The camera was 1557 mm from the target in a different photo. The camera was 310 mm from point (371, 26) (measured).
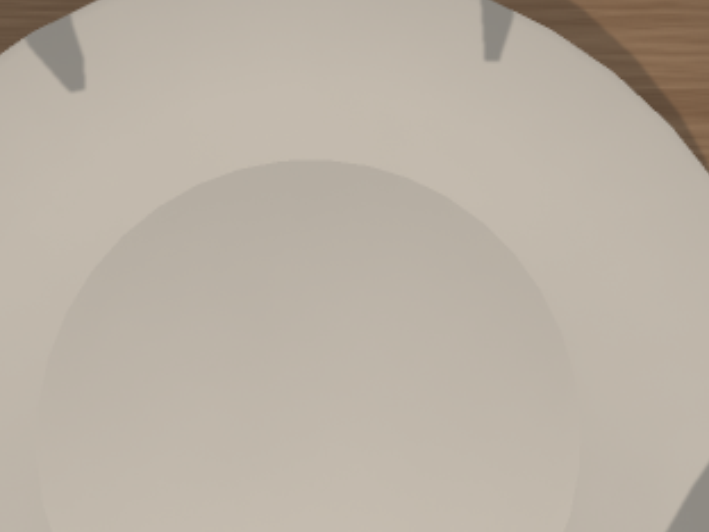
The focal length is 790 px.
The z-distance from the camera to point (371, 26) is 310 mm.
